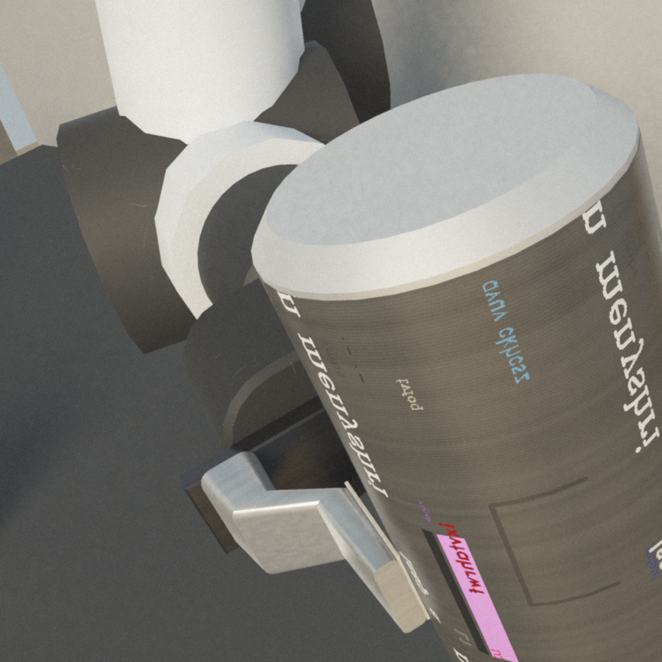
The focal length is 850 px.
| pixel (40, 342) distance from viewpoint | 64.8 centimetres |
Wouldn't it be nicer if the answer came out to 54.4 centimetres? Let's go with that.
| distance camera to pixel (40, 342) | 64.8 centimetres |
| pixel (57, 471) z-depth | 49.8 centimetres |
